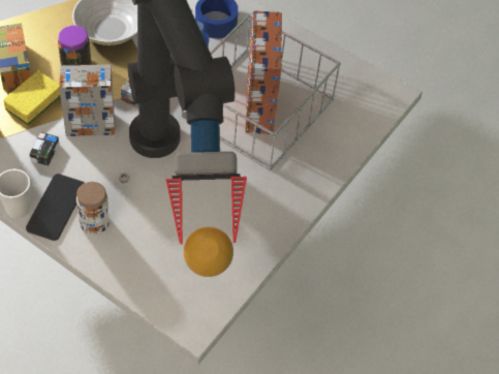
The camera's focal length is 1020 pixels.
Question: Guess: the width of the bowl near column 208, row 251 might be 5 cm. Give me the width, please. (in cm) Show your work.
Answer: Depth ~ 171.6 cm
Endpoints: (183, 251), (232, 251)
Apparent size = 232 - 183 = 49 px
True size = depth * apparent size / focal length = 171.6 * 49 / 1020 = 8.2 cm
